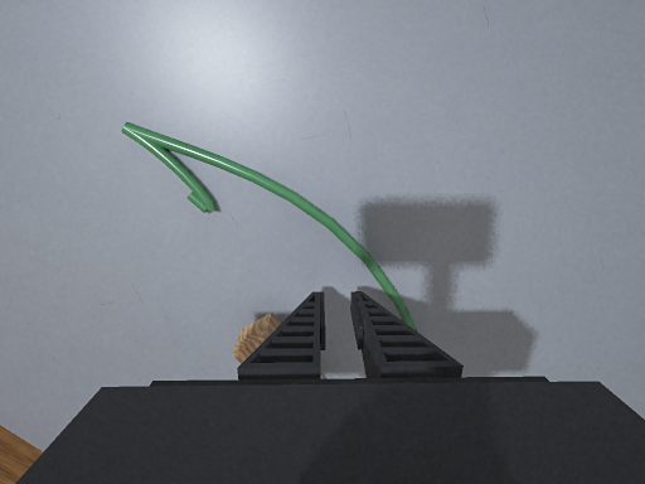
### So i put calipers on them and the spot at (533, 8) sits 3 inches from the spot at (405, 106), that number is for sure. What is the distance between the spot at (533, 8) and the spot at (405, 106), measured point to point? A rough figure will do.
3 inches

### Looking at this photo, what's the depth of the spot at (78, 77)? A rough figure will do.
6 inches

